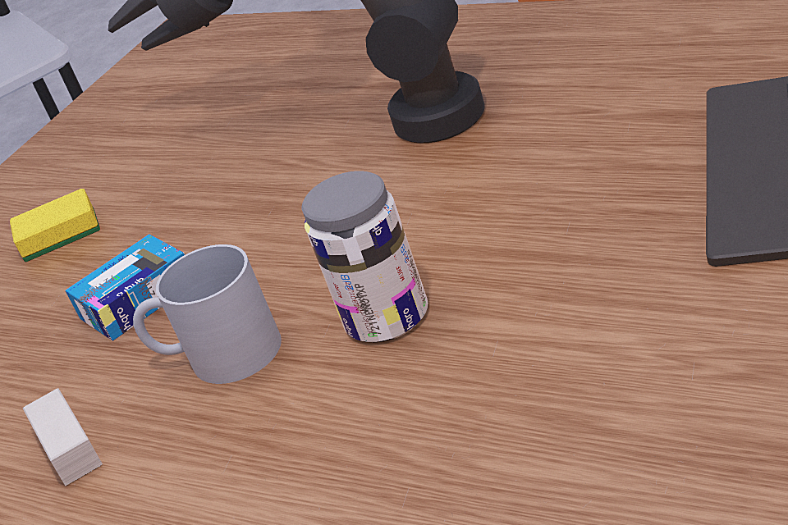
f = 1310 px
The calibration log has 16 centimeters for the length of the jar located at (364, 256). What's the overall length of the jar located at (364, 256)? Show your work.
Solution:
Real size = 16.0 cm (as stated)
So the length is 16.0 cm.
